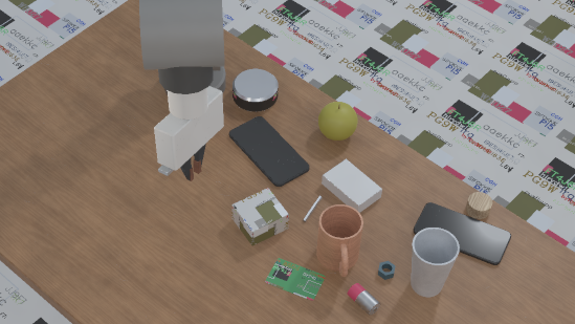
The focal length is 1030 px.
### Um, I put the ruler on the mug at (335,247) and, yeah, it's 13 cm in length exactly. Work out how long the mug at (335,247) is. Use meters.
0.13 m.

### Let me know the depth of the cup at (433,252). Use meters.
Around 1.98 m.

